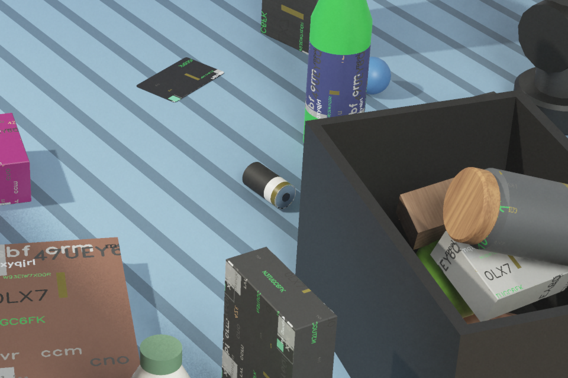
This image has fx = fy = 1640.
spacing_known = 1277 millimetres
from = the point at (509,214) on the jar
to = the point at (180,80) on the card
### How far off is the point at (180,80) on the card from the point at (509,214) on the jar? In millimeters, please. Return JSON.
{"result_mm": 1277}

